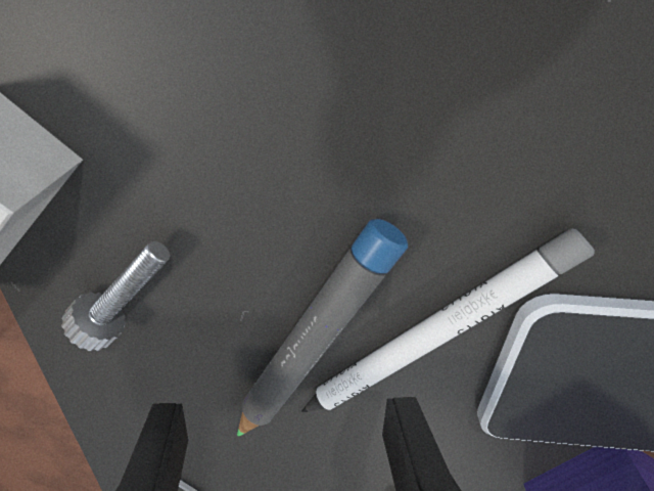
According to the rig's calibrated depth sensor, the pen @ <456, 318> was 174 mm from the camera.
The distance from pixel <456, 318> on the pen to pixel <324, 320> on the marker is 51 mm.
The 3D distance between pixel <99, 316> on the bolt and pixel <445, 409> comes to 164 mm.
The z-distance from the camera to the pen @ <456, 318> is 174 mm.
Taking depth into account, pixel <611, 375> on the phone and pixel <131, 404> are 223 mm apart.
